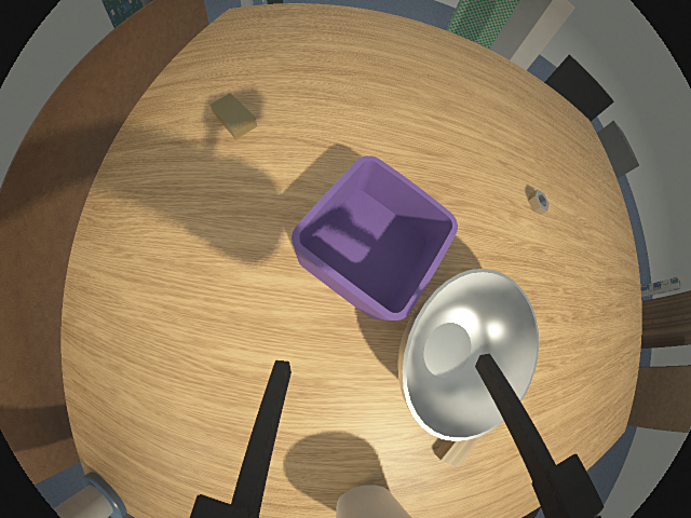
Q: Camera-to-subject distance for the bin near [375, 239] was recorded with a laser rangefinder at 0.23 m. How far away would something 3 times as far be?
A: 0.69 m
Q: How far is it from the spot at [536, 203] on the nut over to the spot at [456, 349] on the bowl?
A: approx. 0.245 m
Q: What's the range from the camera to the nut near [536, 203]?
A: approx. 0.266 m
